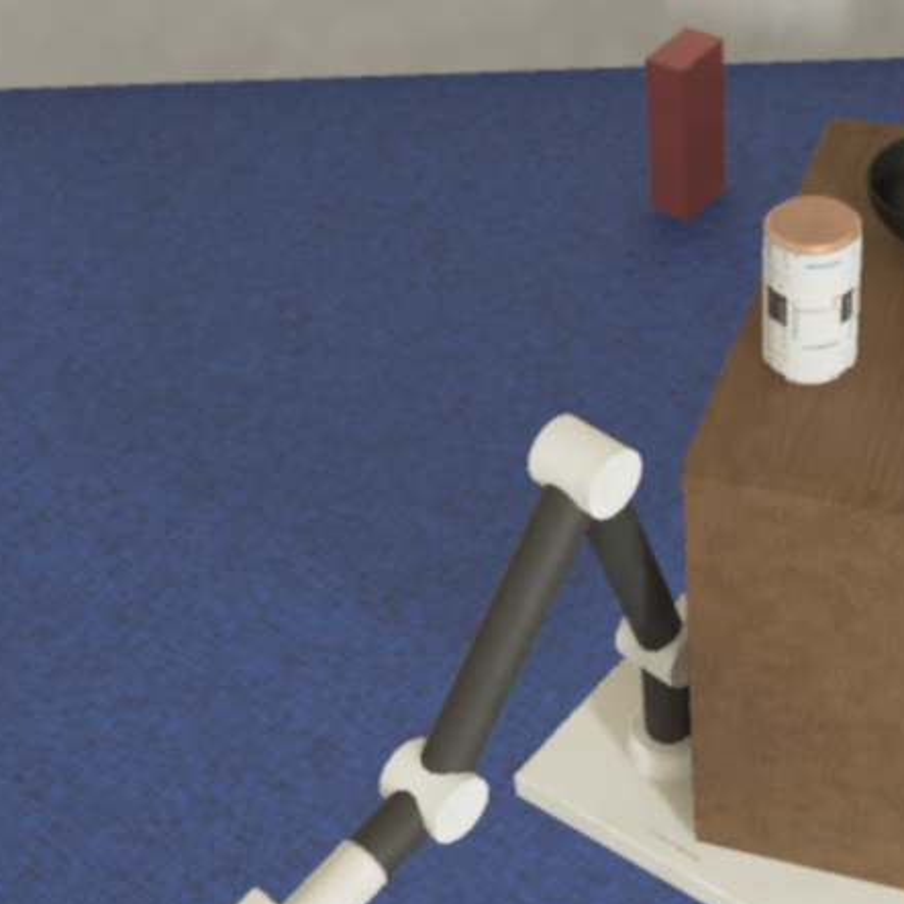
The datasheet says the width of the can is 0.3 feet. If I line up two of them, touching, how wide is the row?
Going by the figure you gave, it's 0.6 feet.

